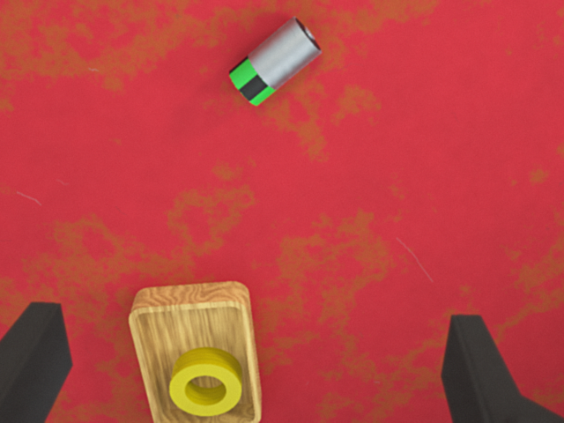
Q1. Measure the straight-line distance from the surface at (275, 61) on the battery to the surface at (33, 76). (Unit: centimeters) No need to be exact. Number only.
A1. 15

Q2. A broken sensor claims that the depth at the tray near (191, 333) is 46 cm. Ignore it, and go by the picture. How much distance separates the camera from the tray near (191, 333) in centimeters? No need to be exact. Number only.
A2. 48

